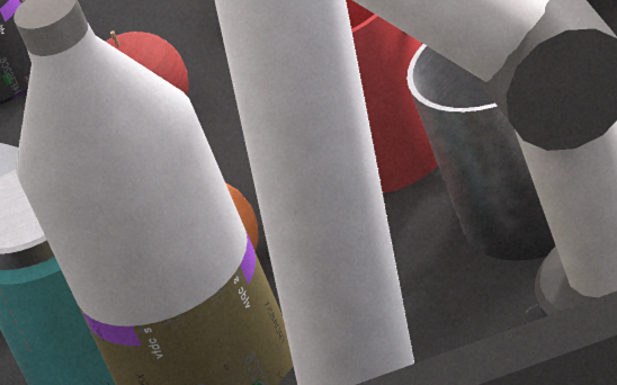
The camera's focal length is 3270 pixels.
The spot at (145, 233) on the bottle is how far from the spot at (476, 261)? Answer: I get 29.4 centimeters.
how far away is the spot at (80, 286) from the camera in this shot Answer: Estimated at 154.5 centimeters.
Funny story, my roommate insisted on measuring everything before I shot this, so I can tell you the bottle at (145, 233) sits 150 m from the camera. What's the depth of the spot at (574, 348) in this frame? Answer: The camera is 99.1 centimeters from the spot at (574, 348).
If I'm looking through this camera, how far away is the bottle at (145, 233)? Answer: It looks closer to 151.2 centimeters, so I'd double-check that 150 m.
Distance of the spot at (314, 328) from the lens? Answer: Looks like 143.3 centimeters.
